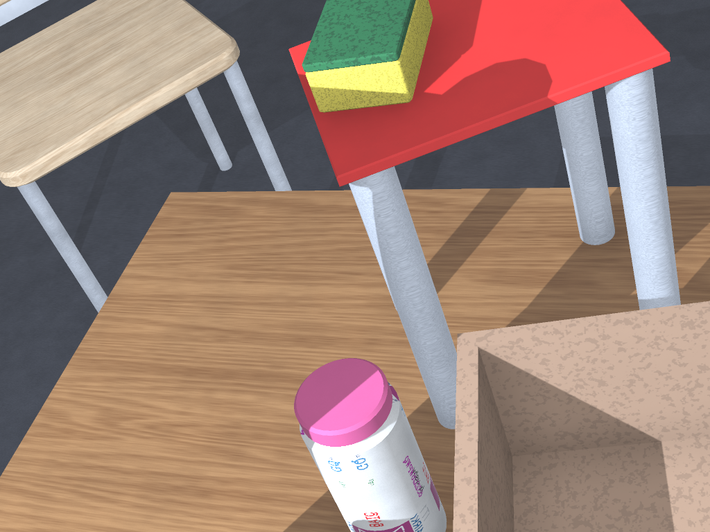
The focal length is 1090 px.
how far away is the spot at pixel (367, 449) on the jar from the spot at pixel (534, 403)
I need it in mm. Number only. 139
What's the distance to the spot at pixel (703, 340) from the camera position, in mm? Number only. 660
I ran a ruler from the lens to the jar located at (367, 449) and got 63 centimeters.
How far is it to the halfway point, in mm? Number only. 315
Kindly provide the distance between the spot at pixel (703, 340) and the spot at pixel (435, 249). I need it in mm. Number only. 315
